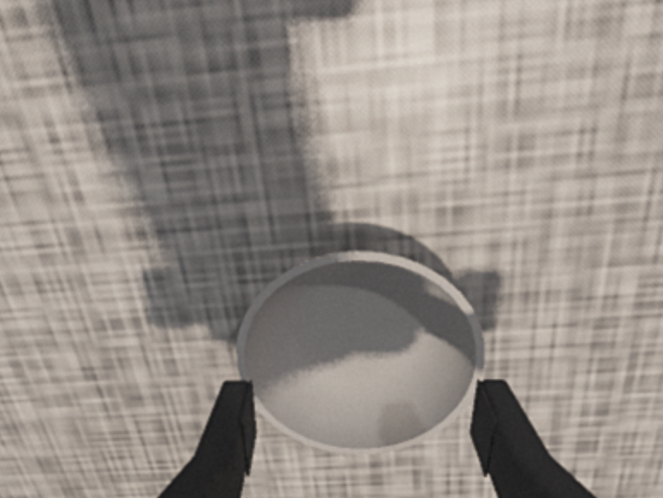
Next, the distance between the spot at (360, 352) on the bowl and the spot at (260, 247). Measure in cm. About 6 centimetres, straight-line.
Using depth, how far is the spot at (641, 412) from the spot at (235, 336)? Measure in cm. About 17.9 centimetres apart.
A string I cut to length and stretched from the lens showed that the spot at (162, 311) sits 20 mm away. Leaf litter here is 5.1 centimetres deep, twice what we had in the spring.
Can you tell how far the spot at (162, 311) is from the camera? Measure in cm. About 20 centimetres, going by the photo. Is 20 mm a typo?
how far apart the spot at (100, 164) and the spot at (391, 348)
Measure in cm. Roughly 13.2 centimetres.
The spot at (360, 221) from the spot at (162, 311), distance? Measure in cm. Just about 9 centimetres.
